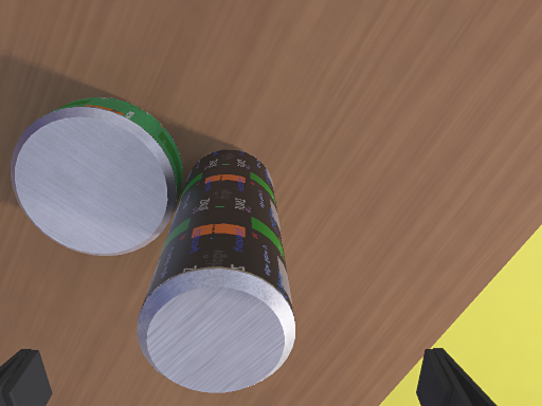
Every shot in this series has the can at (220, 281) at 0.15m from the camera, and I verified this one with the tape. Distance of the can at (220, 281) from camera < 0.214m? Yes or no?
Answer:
yes
